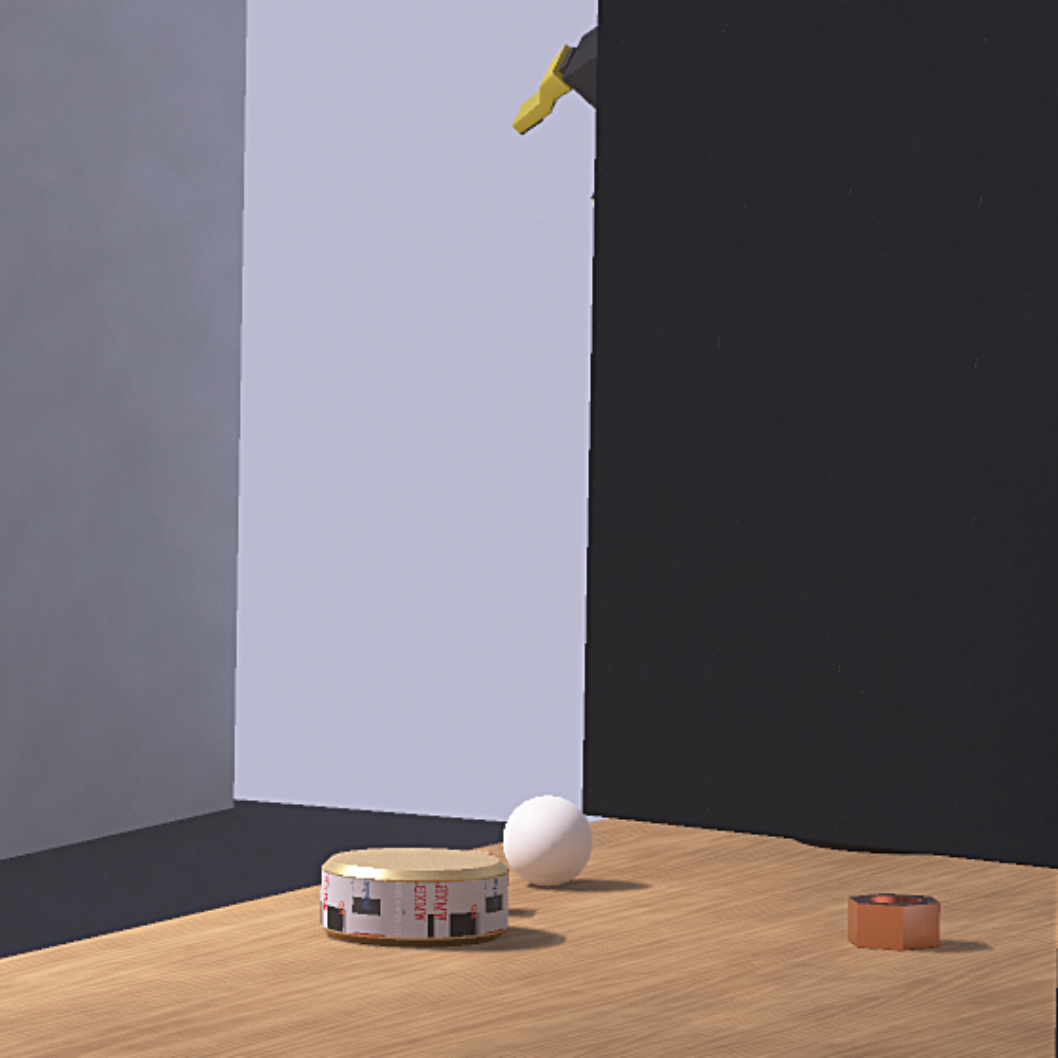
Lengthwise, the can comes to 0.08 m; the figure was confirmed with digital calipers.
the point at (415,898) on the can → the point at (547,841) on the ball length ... 0.19 m.
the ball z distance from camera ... 4.08 m.
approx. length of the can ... 0.08 m.
